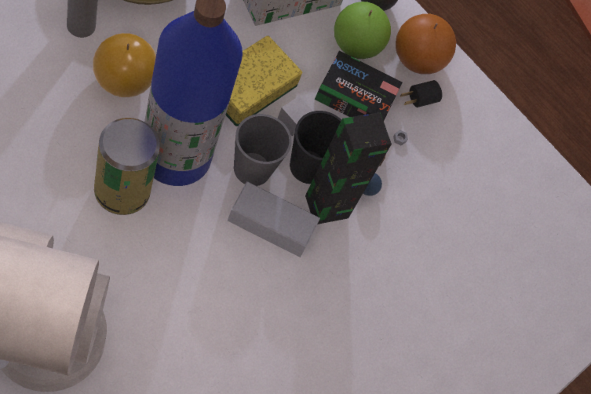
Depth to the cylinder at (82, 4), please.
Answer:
~1365 mm
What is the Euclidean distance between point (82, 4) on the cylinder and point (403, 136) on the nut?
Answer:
~432 mm
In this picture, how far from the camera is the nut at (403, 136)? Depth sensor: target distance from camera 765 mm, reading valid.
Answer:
765 mm
